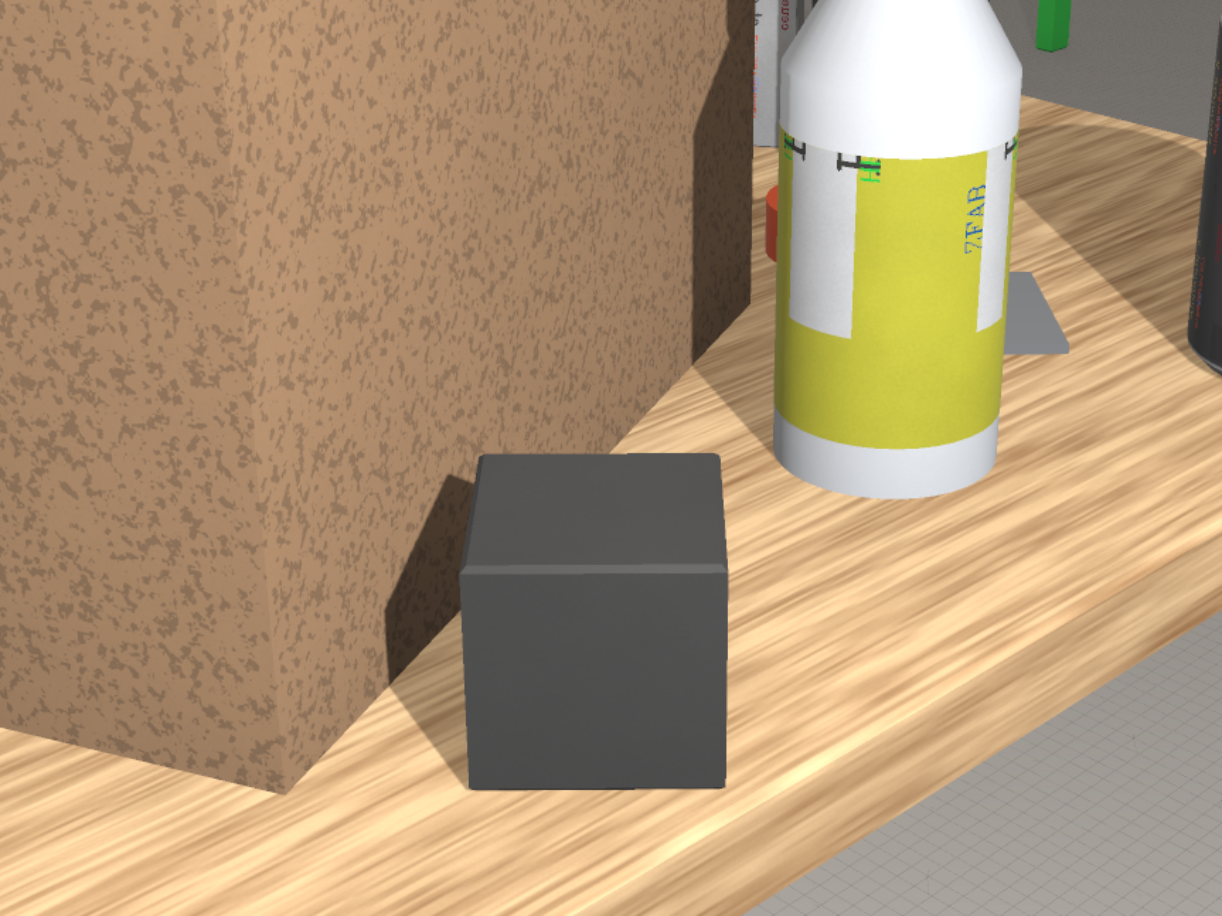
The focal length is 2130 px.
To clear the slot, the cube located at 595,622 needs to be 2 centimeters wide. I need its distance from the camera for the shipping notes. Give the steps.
Actual size ≈ 5.4 cm
Edge pixels: (462, 621), (727, 621)
Size in the image = 727 - 462 = 265 px
Depth = focal length × actual size / size in the image = 2130 × 5.4 / 265 = 43.4 cm
